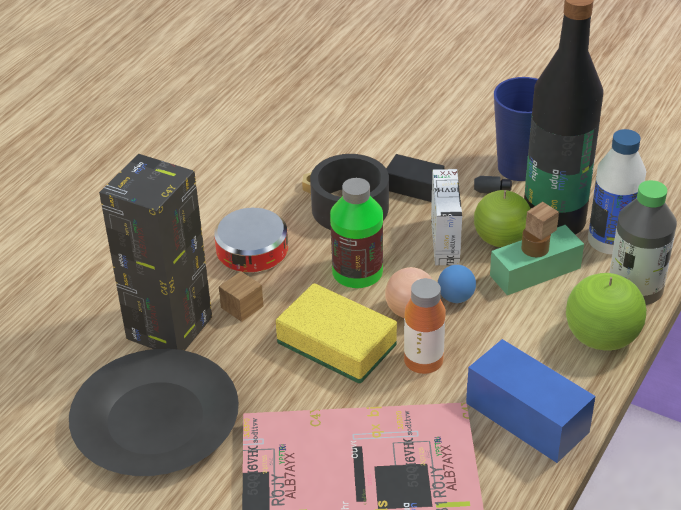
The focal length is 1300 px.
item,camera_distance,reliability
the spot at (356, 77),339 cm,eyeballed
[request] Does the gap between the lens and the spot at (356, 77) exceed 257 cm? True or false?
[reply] false
